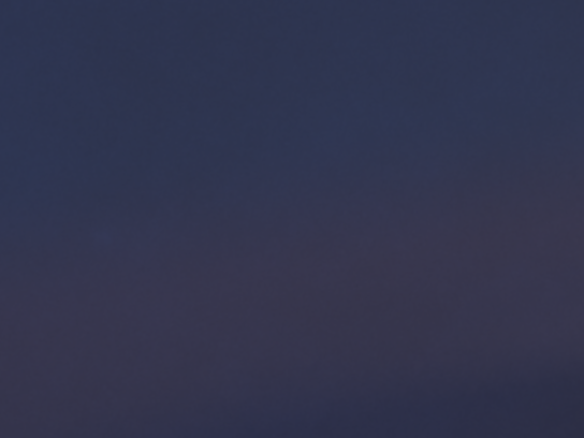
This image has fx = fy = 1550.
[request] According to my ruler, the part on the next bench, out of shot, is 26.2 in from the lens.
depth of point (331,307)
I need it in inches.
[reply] 9.6
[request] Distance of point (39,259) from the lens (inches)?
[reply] 8.5
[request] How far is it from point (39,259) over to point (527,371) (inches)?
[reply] 3.9
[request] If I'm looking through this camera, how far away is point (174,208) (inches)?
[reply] 8.7
